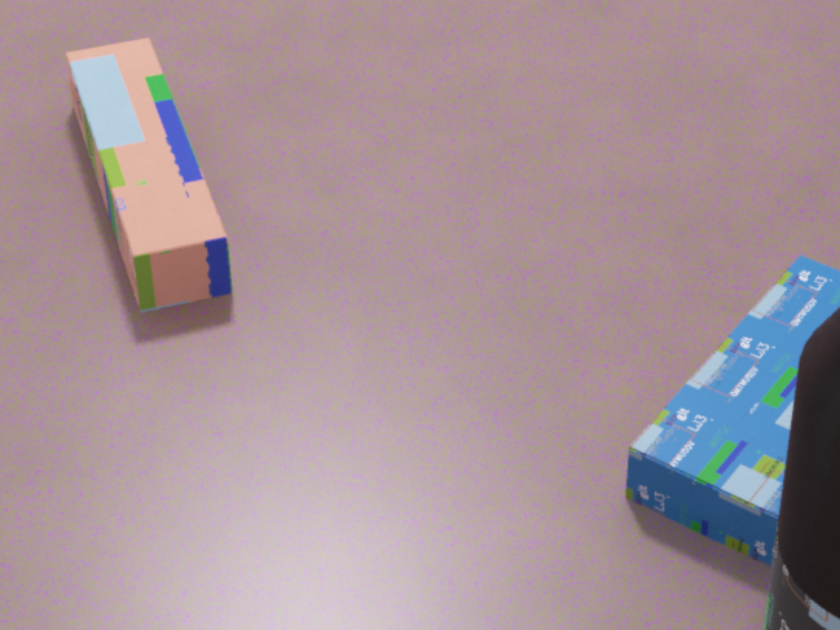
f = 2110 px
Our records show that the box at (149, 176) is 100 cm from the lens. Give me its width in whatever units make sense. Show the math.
Depth ≈ 100.0 cm (given)
Edge pixels: (101, 188), (196, 157)
Size in pixels = √((196 − 101)² + (188 − 157)²) = 100 px
Real size = depth × size in pixels / focal length = 100.0 × 100 / 2110 = 4.7 cm
